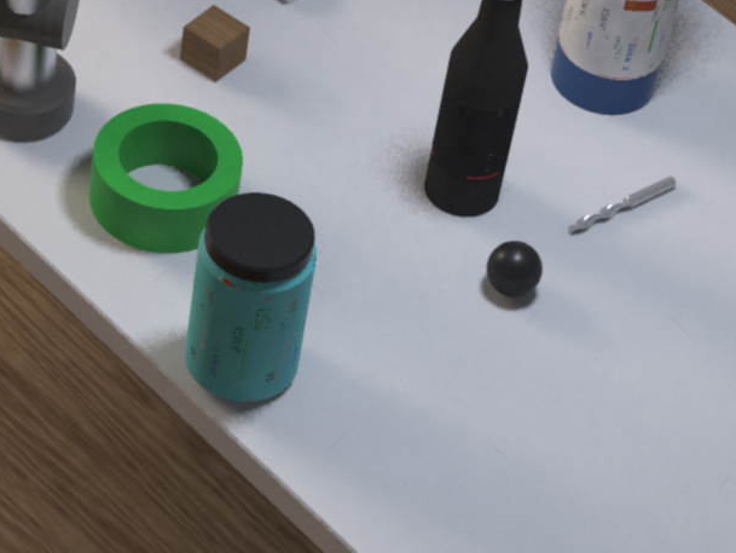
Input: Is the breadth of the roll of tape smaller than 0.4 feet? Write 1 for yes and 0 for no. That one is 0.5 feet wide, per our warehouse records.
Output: 0
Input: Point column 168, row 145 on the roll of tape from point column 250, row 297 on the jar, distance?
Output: It comes to 1.2 feet.
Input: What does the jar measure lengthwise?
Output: 0.7 feet end to end.
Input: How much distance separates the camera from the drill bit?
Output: It's 10.5 feet away.
